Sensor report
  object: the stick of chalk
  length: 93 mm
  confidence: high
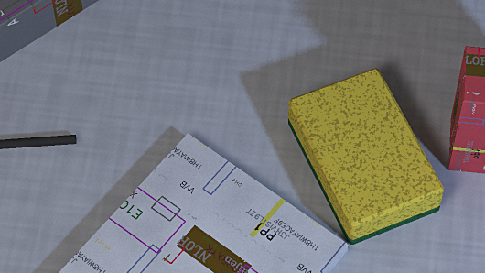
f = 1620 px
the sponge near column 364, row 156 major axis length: 101 mm
